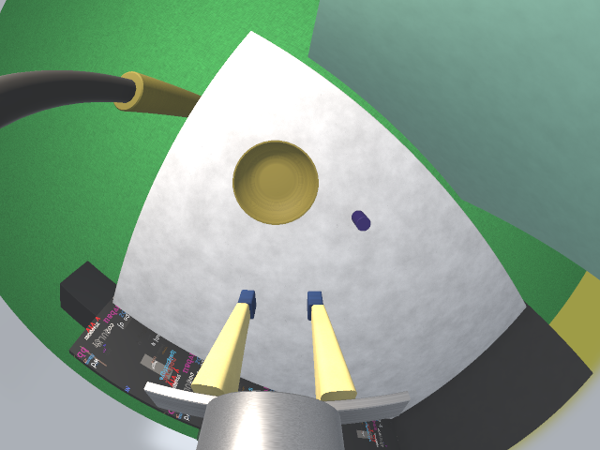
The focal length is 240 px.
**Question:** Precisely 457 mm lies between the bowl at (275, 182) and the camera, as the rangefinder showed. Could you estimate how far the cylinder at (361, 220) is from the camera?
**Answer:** The camera is 447 mm from the cylinder at (361, 220).

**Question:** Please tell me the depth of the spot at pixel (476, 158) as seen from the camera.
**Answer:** It's 756 mm away.

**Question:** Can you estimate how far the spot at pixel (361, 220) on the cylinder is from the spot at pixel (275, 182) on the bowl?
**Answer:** 178 mm

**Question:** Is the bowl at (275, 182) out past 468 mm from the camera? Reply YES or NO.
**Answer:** NO

